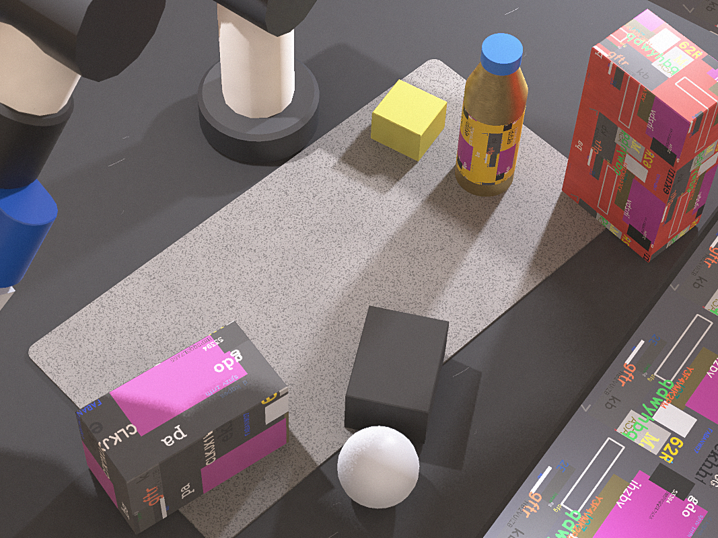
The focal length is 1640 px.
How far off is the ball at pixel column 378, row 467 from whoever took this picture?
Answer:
Roughly 1108 mm
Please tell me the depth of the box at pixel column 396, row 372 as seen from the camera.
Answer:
Roughly 1158 mm
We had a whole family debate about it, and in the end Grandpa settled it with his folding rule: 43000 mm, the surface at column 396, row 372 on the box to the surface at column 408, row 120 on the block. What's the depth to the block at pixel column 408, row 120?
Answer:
Roughly 1308 mm
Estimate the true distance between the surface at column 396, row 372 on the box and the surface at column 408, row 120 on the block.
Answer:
That 43000 mm doesn't fit this picture. I'd estimate 244 mm.
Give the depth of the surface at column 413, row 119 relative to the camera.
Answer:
Roughly 1308 mm
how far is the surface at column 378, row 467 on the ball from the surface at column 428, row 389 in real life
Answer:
Roughly 75 mm
